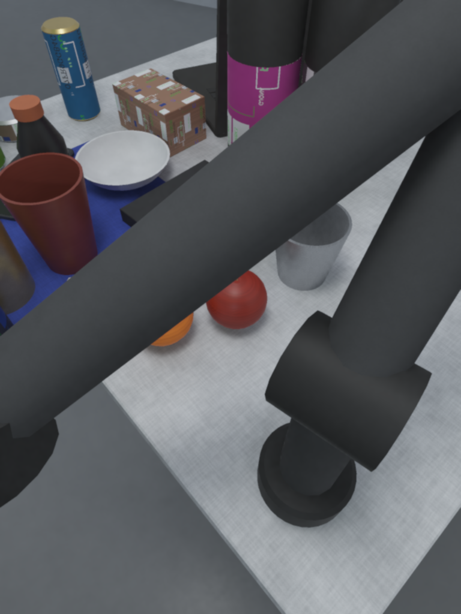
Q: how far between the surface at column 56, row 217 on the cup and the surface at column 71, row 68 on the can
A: 34.4 cm
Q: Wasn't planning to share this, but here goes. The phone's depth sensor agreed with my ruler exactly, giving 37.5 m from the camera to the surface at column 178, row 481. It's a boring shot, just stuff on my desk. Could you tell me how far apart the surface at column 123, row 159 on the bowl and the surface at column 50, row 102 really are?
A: 23.3 cm
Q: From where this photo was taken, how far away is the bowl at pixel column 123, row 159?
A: 62.3 cm
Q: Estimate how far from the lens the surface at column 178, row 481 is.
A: I think there's been a mix-up: it looks like 37.5 cm, not 37.5 m.
